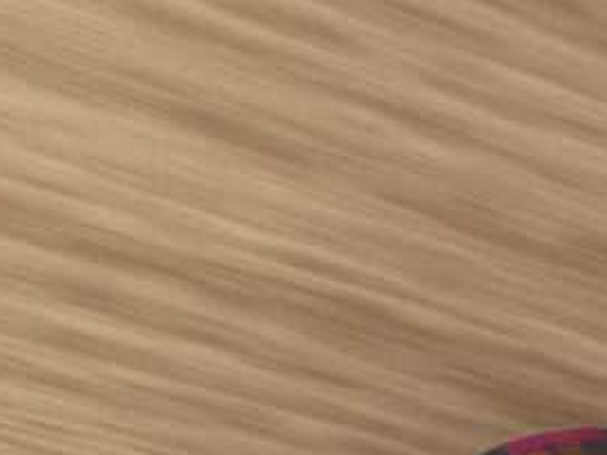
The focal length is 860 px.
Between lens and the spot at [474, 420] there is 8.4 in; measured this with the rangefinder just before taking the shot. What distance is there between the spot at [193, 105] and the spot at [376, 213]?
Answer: 1.9 in
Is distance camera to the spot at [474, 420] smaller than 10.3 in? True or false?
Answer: True
